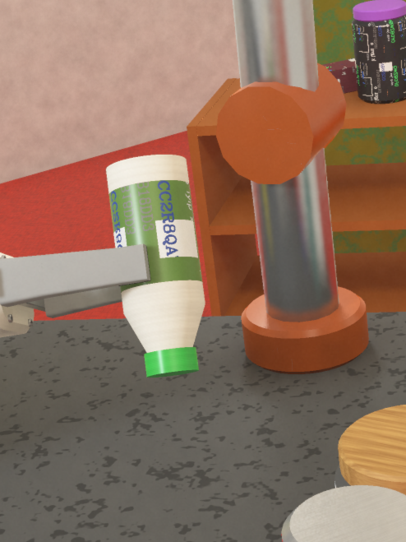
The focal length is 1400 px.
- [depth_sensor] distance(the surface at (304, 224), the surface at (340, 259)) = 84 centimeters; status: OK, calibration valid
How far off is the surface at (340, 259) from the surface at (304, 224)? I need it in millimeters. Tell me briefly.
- Using the given value, 840mm.
